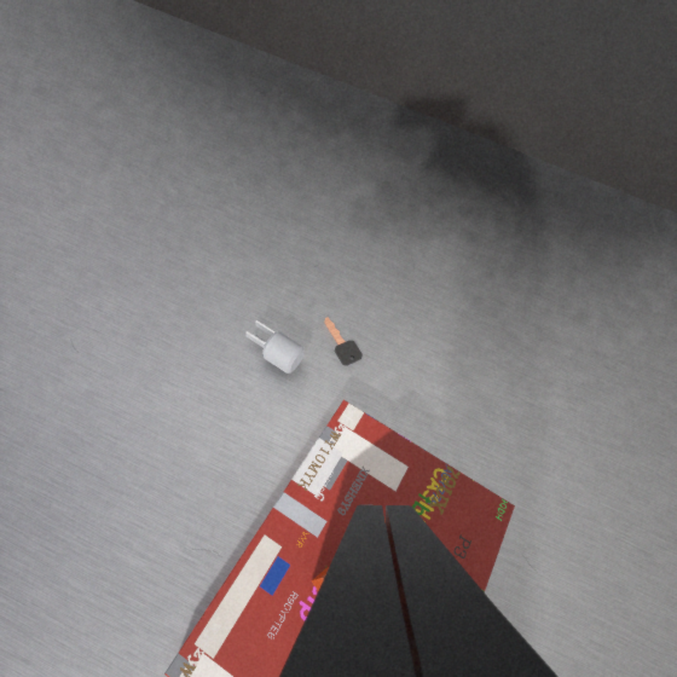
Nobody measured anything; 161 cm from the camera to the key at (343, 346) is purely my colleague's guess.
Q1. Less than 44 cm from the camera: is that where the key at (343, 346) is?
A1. yep

